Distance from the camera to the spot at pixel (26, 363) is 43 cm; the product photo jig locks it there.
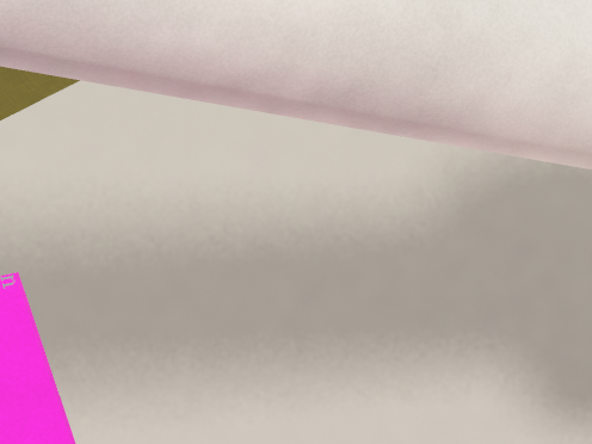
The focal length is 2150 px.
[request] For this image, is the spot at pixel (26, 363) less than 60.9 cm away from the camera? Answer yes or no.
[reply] Yes
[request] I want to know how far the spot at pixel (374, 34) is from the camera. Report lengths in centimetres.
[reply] Measured from the camera, the spot at pixel (374, 34) is 53.4 cm away.
